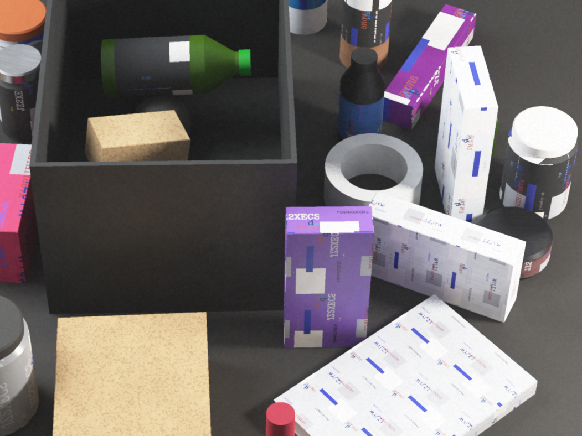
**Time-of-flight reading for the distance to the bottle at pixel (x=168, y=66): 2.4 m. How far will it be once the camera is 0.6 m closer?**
It works out to 1.8 m.

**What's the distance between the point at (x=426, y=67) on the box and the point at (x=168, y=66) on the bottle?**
It comes to 0.4 m.

